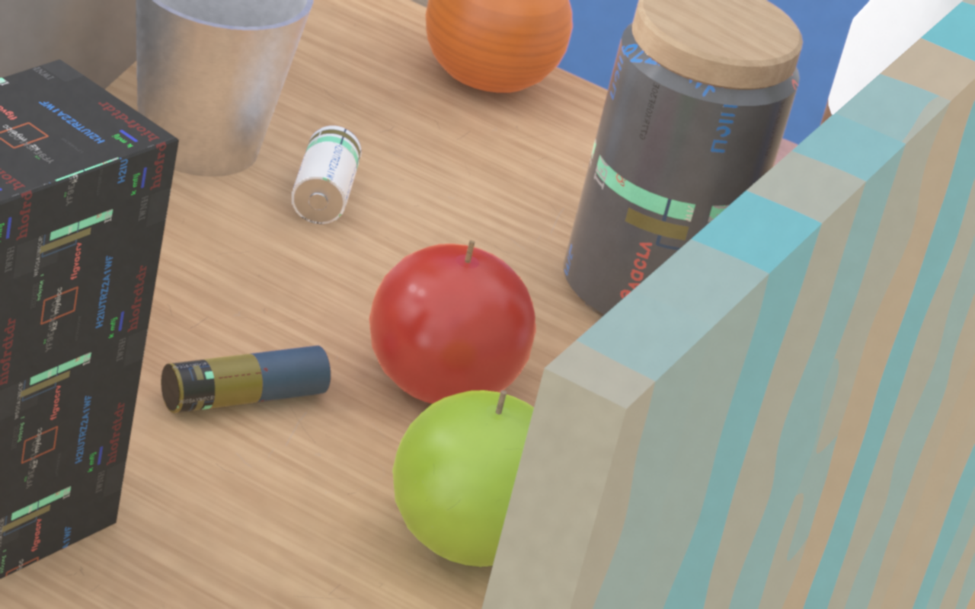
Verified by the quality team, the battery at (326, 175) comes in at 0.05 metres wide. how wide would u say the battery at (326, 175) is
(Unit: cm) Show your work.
Real span ≈ 5.0 cm (given)
No estimate is needed, so the answer is 5.0 cm.
